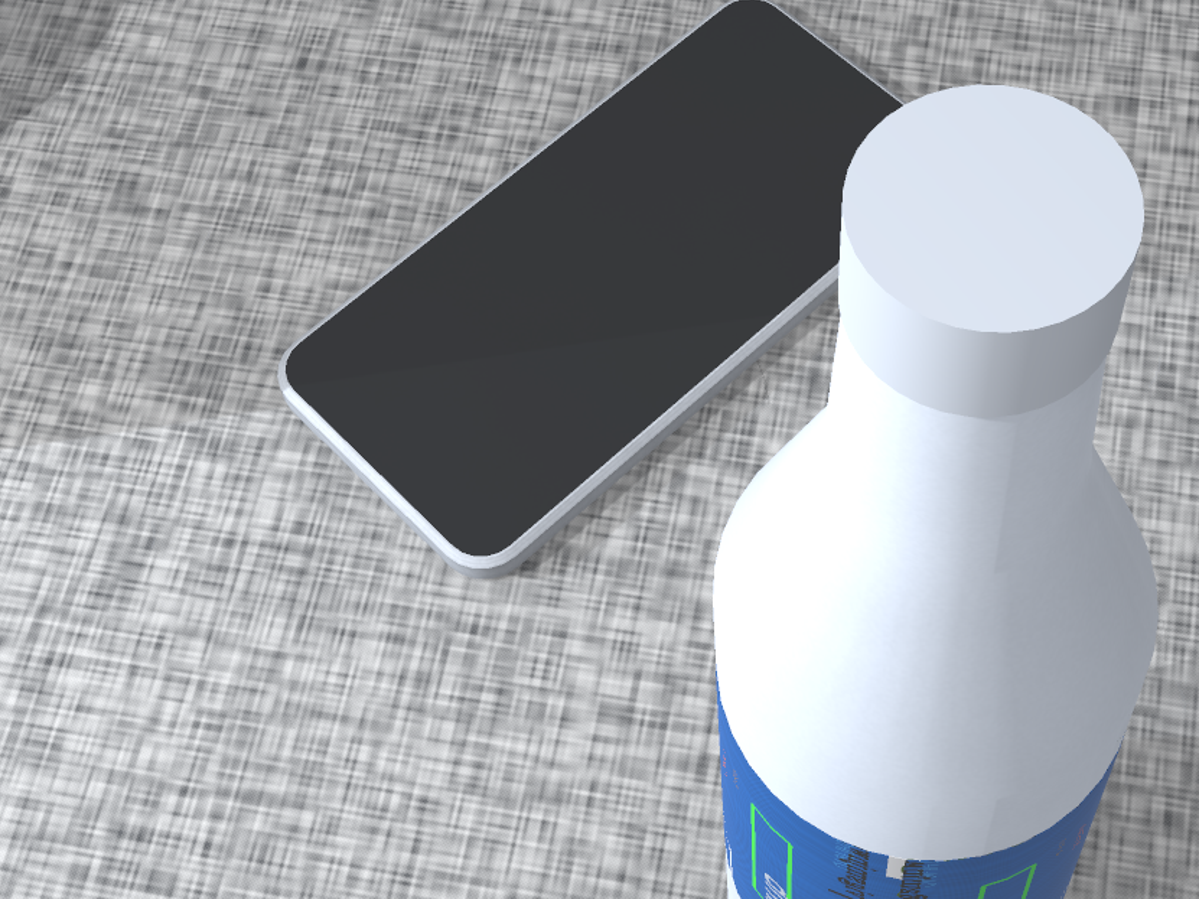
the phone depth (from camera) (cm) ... 48.6
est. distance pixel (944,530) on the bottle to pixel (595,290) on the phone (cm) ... 23.8
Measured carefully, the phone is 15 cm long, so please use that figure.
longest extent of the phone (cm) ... 15
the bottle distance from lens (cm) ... 25.8
